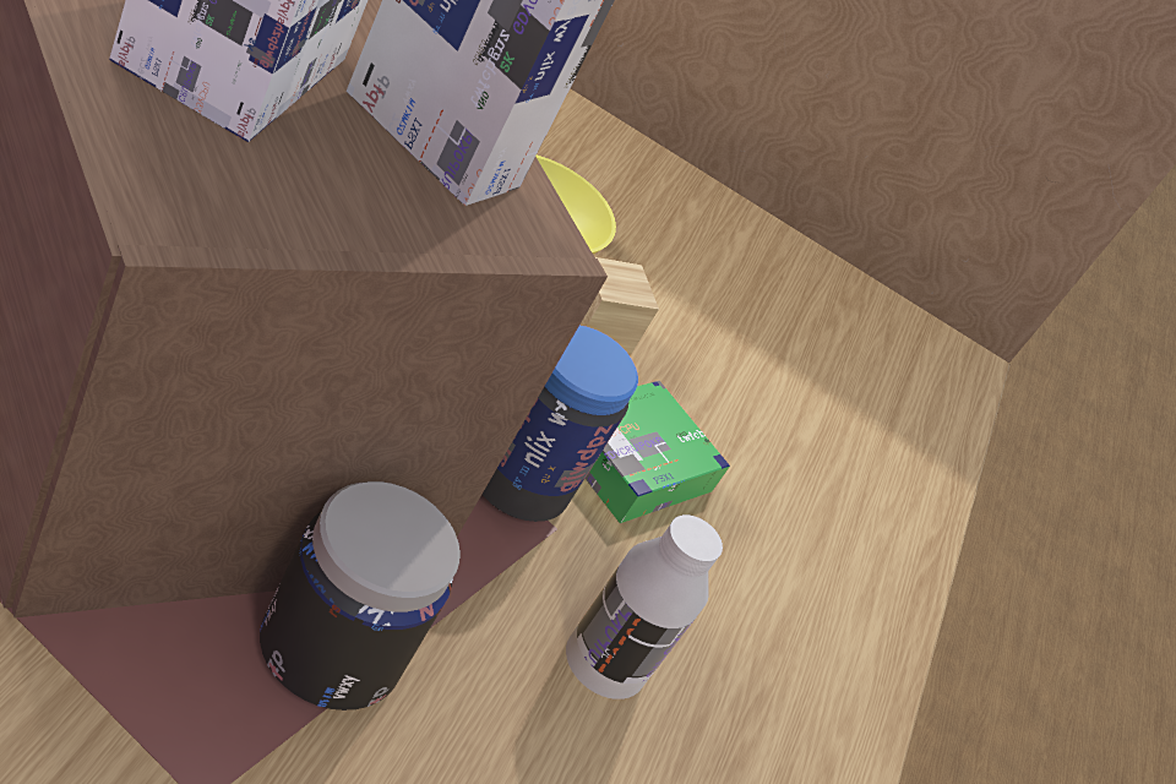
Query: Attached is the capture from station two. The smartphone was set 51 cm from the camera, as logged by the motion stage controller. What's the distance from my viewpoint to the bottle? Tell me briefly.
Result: 81.6 cm or so.
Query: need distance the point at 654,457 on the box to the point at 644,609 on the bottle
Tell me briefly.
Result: Roughly 17.7 cm in a straight line.
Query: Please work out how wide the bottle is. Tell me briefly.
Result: Something like 4.8 cm.
